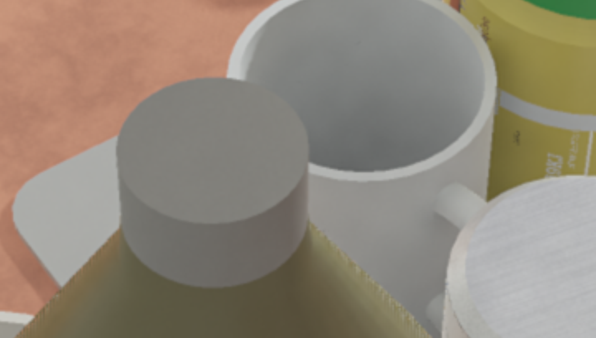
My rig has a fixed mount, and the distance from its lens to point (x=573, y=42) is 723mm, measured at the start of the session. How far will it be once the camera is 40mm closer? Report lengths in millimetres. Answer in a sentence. That comes to 683mm.
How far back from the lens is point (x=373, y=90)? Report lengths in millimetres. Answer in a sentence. The distance between the lens and point (x=373, y=90) is 783mm.
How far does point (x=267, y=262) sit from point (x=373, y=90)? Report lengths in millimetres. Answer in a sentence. In the real scene, point (x=373, y=90) and point (x=267, y=262) are separated by 364mm, point to point.
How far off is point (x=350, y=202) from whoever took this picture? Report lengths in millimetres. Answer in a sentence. The camera depth at point (x=350, y=202) is 713mm.
